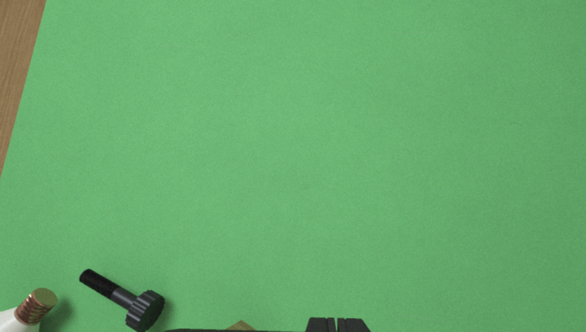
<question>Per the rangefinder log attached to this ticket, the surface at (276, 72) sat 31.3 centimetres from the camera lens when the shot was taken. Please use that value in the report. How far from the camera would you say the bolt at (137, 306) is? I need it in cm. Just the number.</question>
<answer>25.8</answer>
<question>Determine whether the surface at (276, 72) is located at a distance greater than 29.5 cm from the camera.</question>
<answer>Yes</answer>
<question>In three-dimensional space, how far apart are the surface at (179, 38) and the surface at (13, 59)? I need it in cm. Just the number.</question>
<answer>211.9</answer>
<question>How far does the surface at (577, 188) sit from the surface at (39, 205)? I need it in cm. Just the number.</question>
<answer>45.1</answer>
